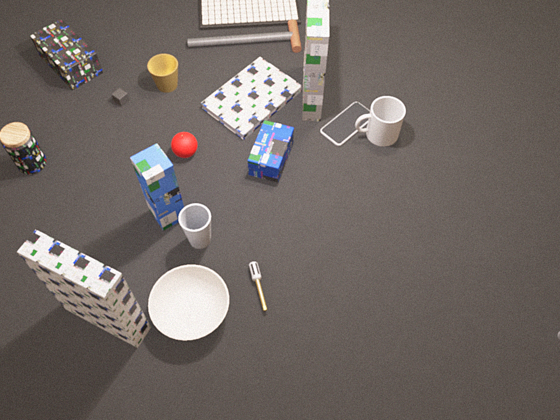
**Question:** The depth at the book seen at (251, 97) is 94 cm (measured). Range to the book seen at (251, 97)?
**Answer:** 94 cm

